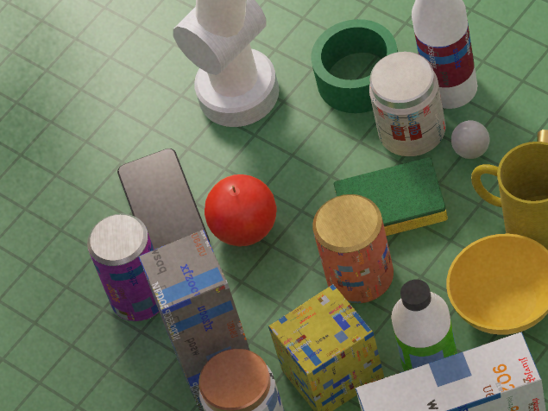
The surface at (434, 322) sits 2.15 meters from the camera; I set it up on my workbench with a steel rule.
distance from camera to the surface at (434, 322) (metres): 2.15
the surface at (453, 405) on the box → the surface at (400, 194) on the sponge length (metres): 0.28
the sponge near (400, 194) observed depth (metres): 2.33
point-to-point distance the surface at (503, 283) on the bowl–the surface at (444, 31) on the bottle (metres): 0.25
